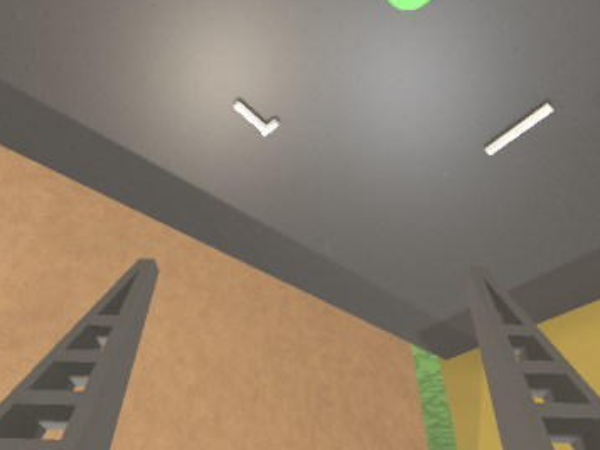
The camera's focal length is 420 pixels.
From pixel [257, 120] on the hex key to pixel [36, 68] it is 6.7 inches.
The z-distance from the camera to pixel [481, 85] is 12.7 inches.
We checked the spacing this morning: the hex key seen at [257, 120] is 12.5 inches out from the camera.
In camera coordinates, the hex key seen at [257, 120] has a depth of 12.5 inches.
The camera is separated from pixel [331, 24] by 10.5 inches.
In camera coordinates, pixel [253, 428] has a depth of 17.4 inches.
